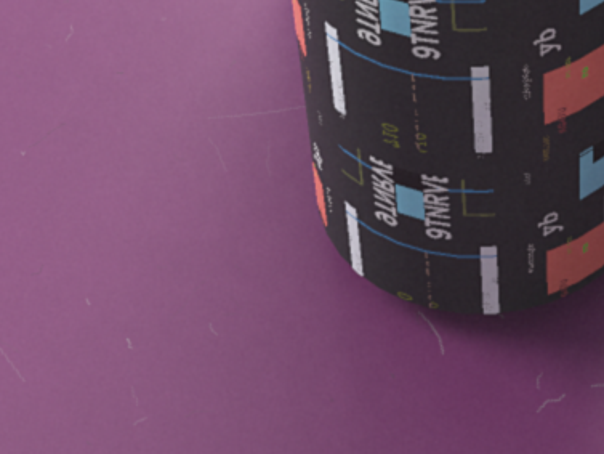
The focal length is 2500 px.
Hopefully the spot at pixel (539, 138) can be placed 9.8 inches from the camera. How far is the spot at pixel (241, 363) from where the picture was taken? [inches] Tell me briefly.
19.7 inches or so.
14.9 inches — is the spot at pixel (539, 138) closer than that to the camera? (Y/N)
N.
